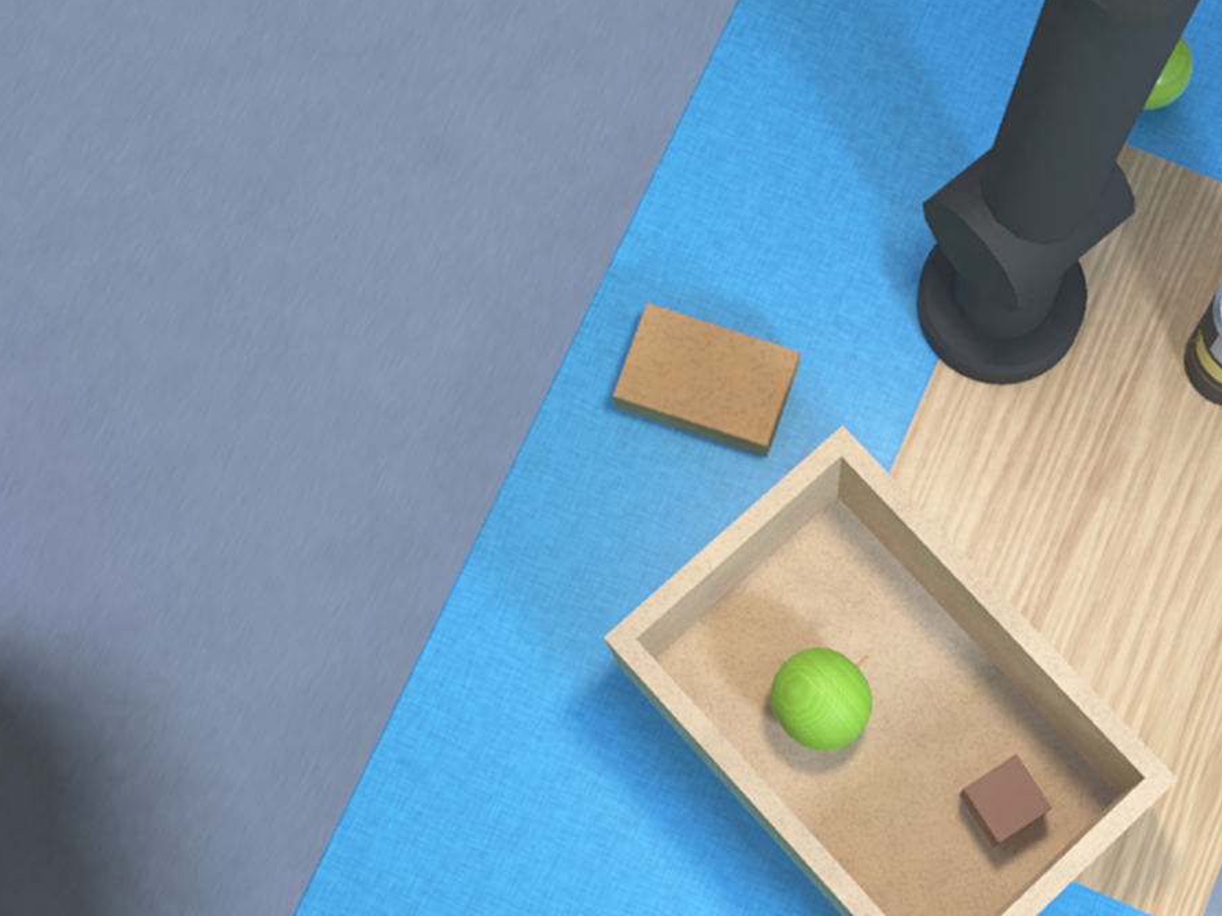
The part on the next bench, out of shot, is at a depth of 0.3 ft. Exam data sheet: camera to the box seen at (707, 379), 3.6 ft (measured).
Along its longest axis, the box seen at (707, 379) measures 0.3 ft.
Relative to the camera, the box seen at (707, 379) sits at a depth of 3.6 ft.
